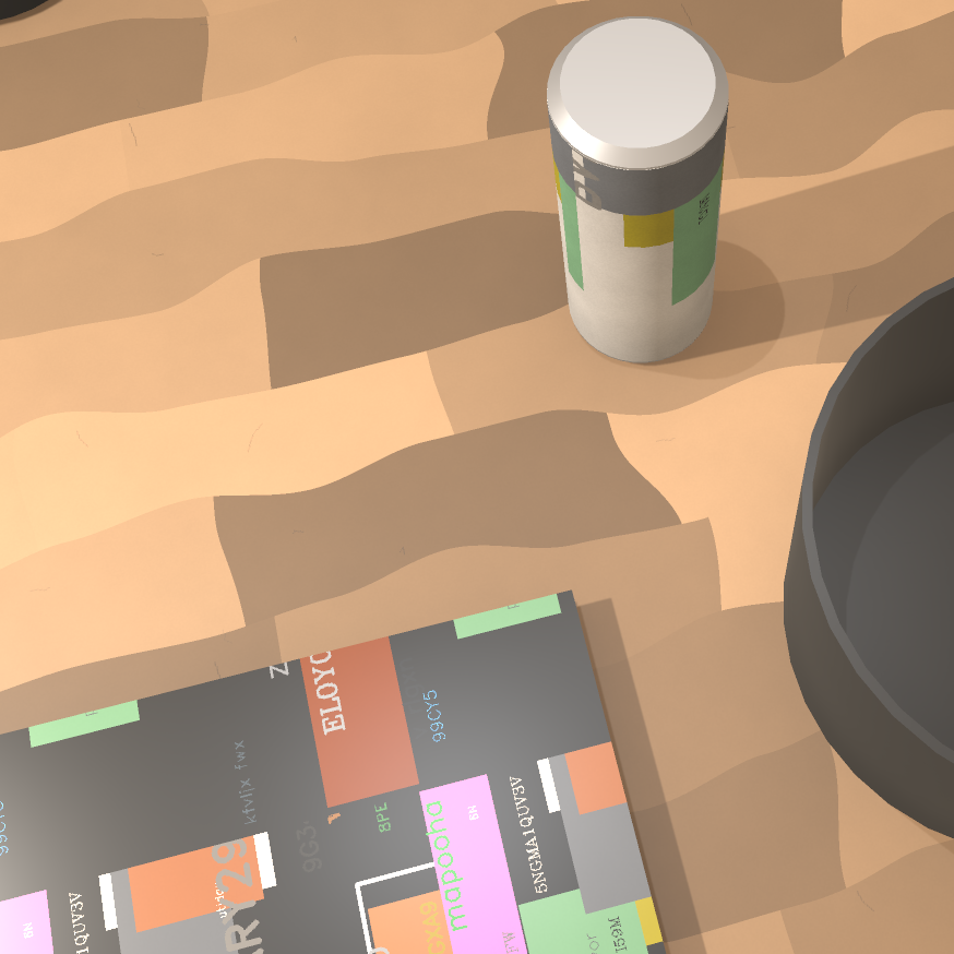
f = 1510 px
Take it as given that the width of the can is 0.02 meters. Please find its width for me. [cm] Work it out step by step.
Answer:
Actual size = 2.0 cm (from the question)
Answer: 2.0 cm
